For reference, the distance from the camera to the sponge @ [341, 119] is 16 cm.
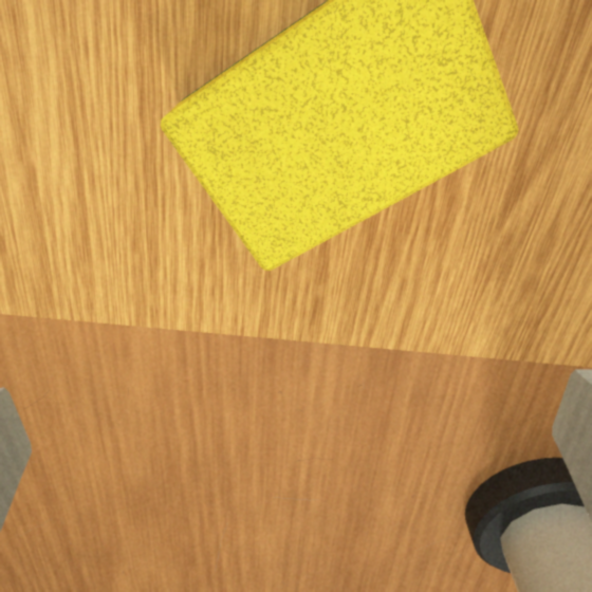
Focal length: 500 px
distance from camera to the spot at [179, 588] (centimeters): 36
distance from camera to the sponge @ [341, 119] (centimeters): 16
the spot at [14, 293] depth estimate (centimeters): 23
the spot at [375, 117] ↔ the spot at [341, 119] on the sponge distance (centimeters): 1
